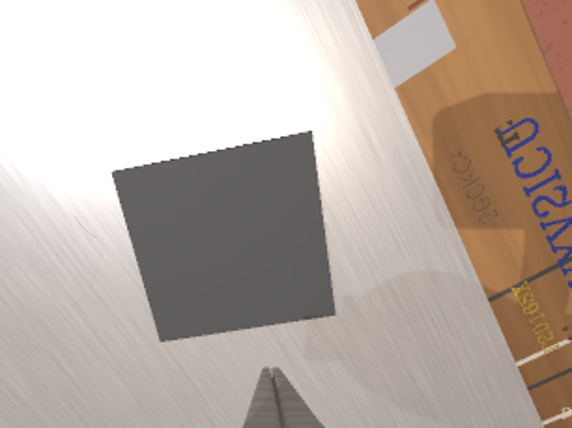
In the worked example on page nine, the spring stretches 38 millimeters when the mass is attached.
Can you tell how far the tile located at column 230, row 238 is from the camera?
205 millimeters
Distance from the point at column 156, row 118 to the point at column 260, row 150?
50 millimeters
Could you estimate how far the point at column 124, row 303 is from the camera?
211 millimeters
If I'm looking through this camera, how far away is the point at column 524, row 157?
216 millimeters
